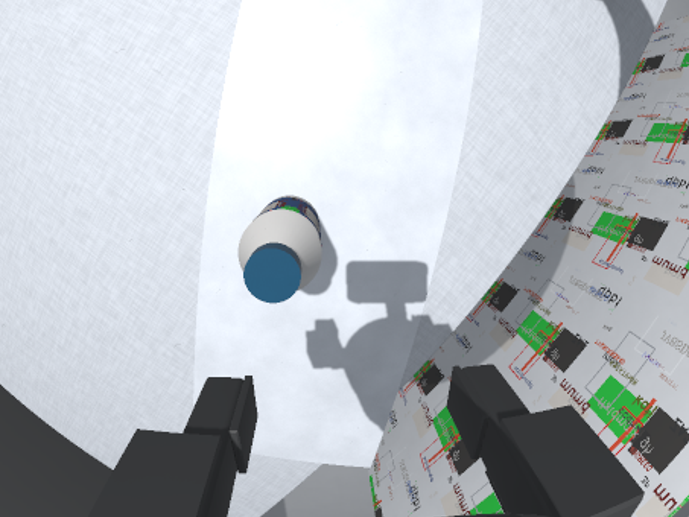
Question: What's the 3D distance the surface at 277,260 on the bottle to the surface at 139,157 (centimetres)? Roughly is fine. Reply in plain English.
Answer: 21 centimeters

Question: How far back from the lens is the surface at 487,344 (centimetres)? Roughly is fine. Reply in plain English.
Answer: Approximately 79 centimeters.

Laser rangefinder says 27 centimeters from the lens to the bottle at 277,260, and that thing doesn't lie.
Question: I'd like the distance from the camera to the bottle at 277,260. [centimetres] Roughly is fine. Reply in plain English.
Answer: 27 centimeters.

